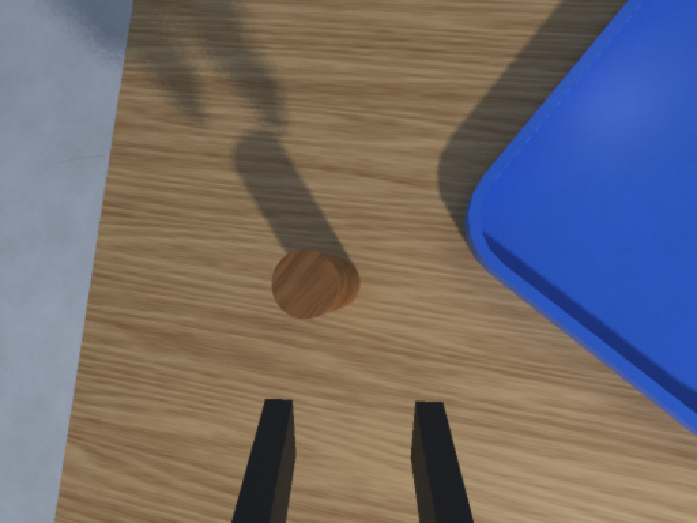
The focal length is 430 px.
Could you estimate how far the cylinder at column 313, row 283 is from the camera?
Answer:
Approximately 185 mm.
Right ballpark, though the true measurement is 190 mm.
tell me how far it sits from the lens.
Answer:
190 mm.
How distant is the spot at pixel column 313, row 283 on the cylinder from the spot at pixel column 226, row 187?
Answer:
Approximately 113 mm.
